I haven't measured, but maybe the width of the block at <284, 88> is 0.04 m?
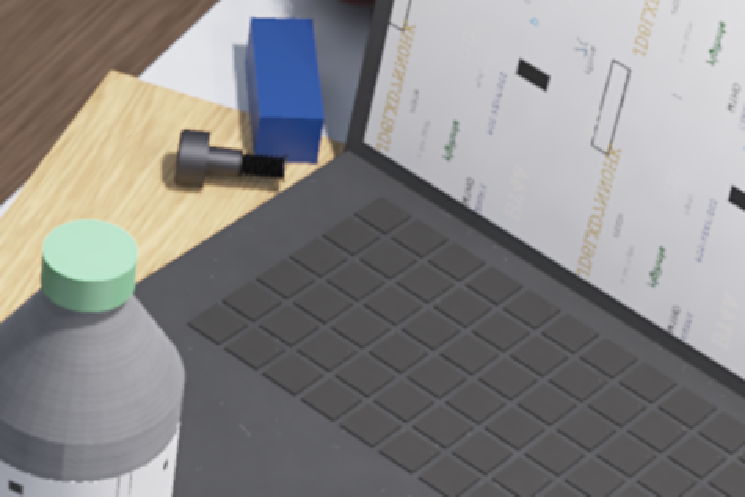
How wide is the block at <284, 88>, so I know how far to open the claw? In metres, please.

Around 0.03 m

